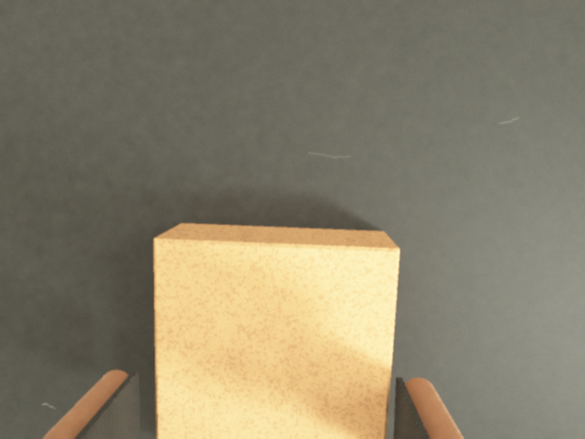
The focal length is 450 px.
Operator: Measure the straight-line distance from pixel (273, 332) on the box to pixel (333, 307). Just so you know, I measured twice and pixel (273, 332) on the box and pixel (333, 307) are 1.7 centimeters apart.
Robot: 1.7 centimeters.
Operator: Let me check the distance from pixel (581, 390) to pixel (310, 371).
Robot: About 9.4 centimeters.
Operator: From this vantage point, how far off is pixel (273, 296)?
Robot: About 11.7 centimeters.
